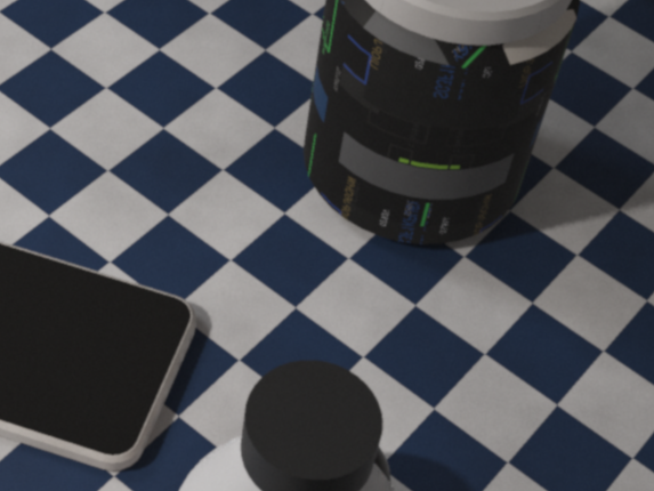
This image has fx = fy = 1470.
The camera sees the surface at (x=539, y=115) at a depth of 0.537 meters.
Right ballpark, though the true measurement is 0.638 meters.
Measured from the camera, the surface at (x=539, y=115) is 0.638 meters away.
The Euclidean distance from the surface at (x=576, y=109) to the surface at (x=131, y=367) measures 0.277 meters.
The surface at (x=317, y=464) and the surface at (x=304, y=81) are 0.395 meters apart.
